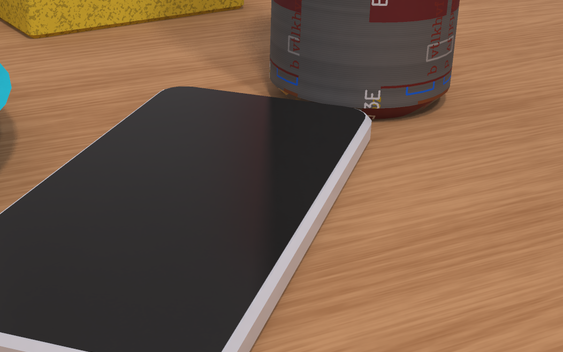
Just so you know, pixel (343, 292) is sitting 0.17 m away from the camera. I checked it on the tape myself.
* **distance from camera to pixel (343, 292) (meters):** 0.17
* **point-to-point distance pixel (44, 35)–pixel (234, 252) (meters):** 0.18
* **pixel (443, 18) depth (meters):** 0.25
